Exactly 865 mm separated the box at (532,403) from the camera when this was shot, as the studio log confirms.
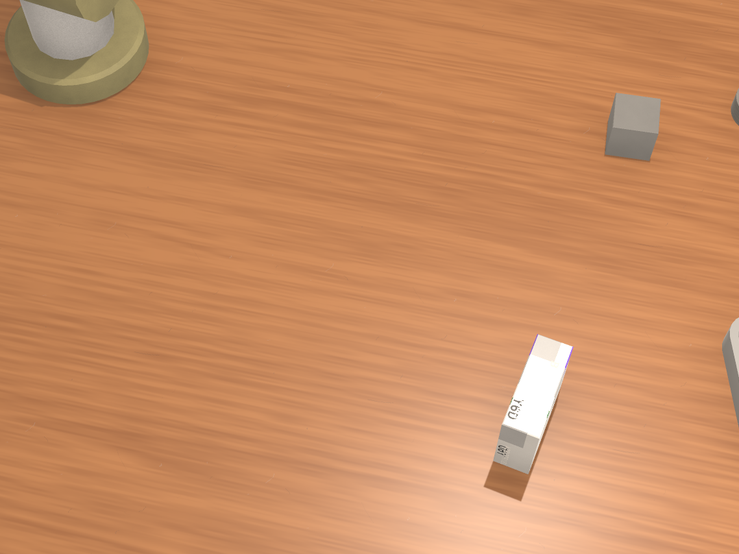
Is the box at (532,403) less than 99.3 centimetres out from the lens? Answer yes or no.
yes
